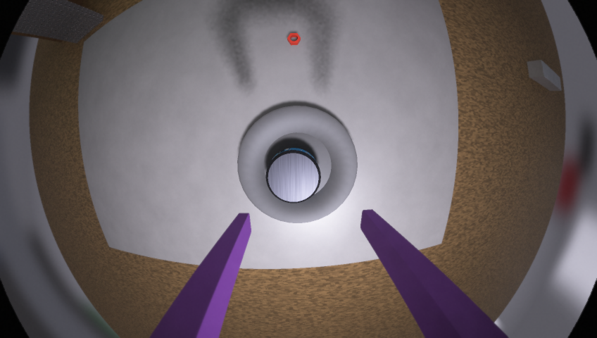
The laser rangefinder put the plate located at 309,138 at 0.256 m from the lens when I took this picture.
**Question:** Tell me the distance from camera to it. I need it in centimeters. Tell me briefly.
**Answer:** Depth: 25.6cm.

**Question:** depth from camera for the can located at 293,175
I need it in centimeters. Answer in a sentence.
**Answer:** It's 23.8cm away.

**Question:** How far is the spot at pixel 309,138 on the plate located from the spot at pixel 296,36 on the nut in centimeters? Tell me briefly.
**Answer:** 14.2cm

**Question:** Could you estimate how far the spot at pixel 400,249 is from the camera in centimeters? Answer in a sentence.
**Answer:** The depth is 6.6cm.

